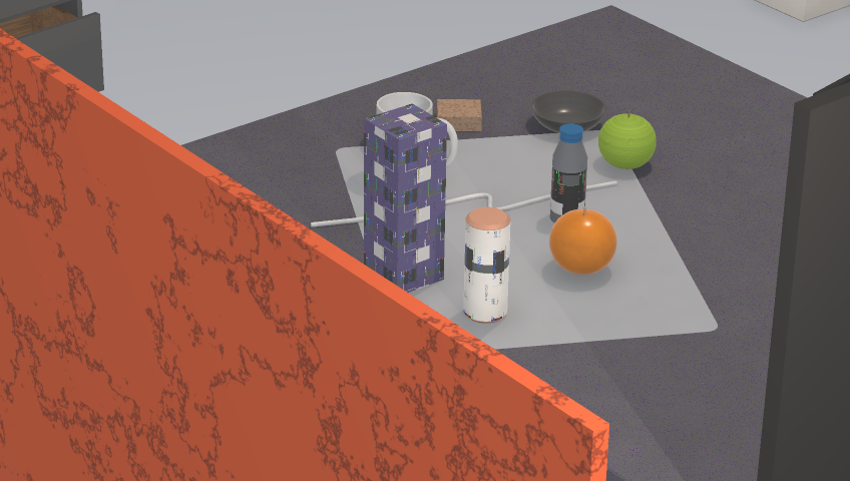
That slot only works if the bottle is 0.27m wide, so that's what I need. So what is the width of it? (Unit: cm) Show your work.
Distance ~ 304.6 cm
Opposite edges: (552, 172), (585, 174)
Size in the image = sqrt((585 - 552)**2 + (174 - 172)**2) = 33 px
Focal length ~ 2390 px
Physical size = distance * size in the image / focal length = 304.6 * 33 / 2390 = 4.2 cm
